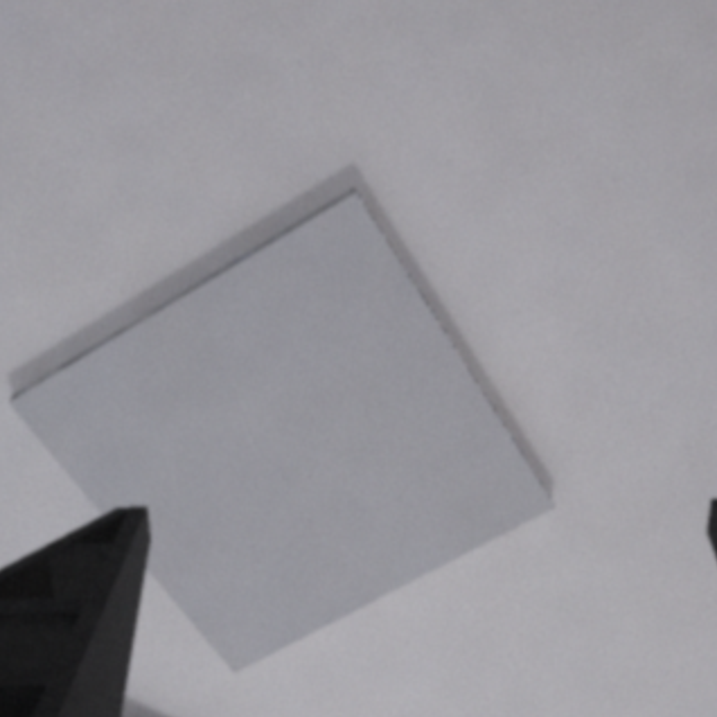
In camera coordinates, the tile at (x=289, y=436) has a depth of 220mm.
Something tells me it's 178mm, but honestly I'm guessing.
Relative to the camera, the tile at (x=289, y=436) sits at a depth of 220mm.
